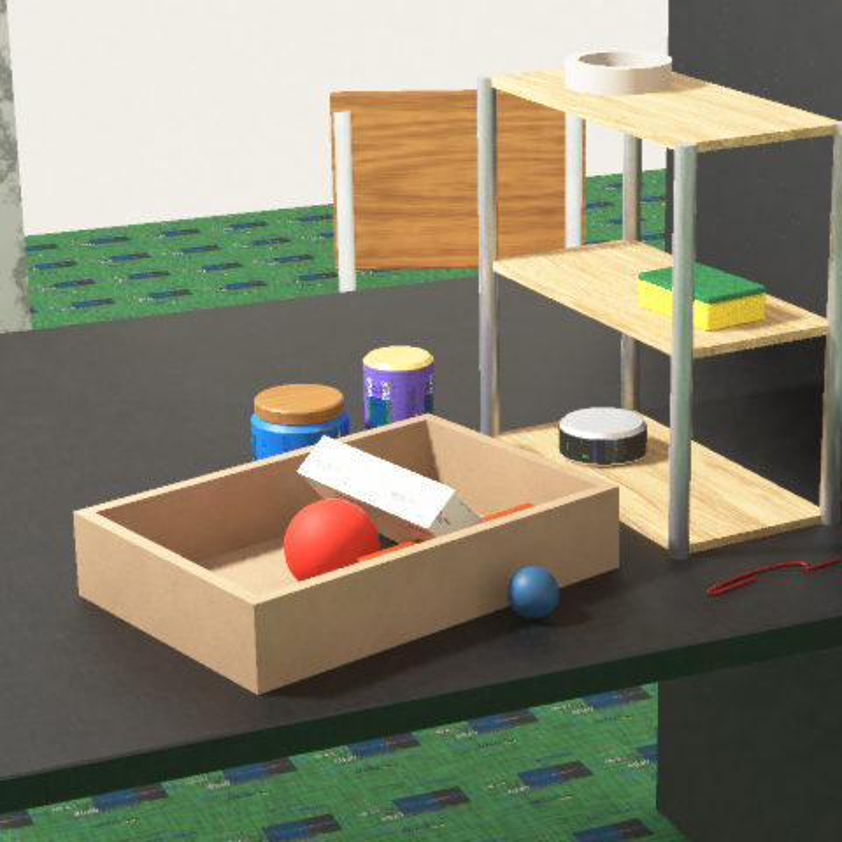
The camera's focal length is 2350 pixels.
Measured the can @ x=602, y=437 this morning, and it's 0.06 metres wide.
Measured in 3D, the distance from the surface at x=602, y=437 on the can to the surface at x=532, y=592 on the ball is 0.26 metres.
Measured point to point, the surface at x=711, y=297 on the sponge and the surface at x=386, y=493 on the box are 0.24 metres apart.
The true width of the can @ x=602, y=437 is 0.06 metres.
